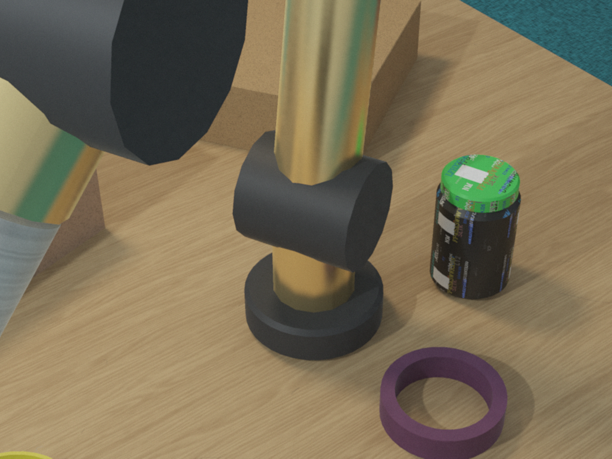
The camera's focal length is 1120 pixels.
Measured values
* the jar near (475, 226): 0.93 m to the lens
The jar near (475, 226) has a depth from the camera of 0.93 m.
